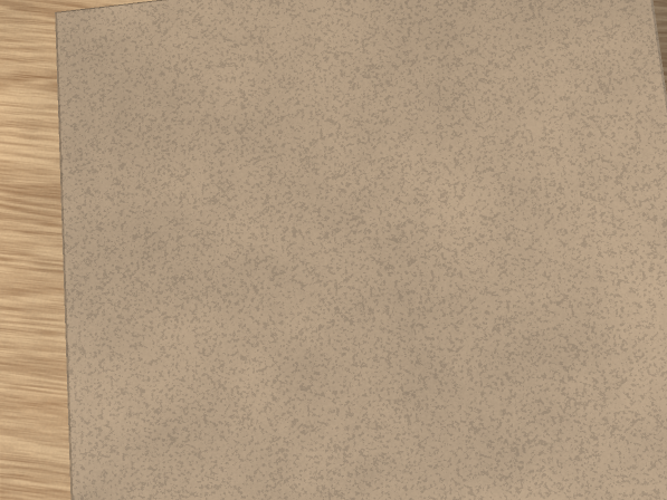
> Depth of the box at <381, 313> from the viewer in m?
Looks like 0.557 meters.
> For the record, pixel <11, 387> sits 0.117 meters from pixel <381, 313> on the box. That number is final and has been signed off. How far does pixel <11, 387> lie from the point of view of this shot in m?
That's 0.595 meters.
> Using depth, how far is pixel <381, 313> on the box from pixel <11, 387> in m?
Straight line: 0.117 meters.
